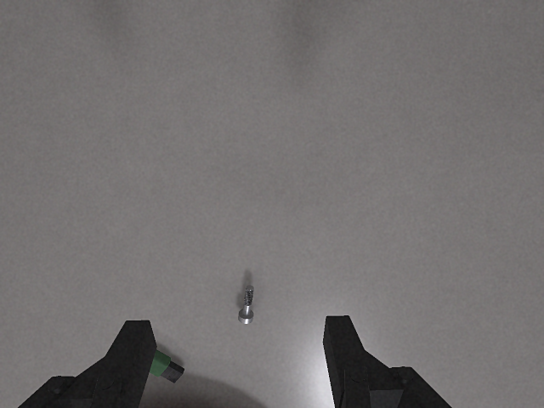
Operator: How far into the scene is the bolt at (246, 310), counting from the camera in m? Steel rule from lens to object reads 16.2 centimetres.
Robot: 0.162
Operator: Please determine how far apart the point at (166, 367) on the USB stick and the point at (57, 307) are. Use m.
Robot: 0.067
